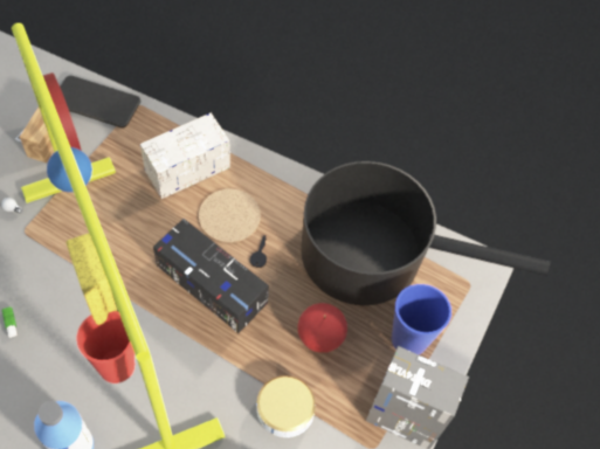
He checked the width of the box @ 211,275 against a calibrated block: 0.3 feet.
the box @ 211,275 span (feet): 0.7
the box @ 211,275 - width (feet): 0.3
